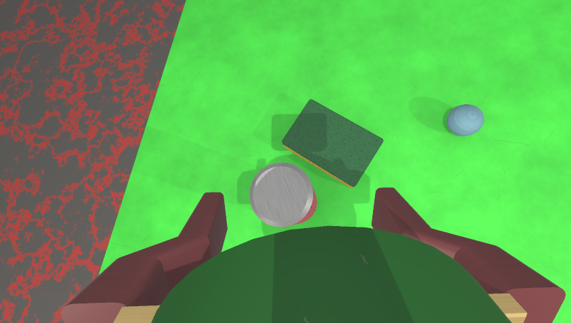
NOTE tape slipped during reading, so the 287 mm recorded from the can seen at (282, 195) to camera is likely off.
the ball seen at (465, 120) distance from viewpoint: 315 mm.
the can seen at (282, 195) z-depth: 226 mm.
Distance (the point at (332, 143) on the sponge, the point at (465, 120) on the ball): 149 mm.
